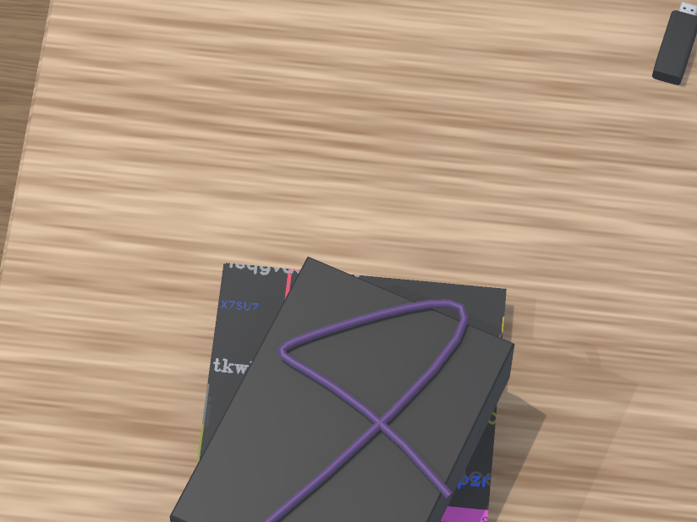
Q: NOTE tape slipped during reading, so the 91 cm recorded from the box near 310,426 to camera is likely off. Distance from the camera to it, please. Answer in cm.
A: 108.9 cm.
